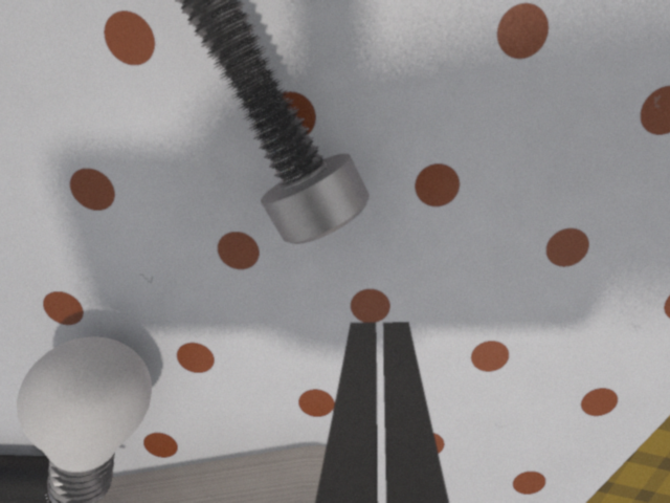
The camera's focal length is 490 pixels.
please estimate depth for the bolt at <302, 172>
The bolt at <302, 172> sits about 4.3 in away.
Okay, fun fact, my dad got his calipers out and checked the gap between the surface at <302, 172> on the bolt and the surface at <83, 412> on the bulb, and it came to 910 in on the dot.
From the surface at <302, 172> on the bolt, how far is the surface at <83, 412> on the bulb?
That 910 in doesn't fit this picture. I'd estimate 3.1 in.
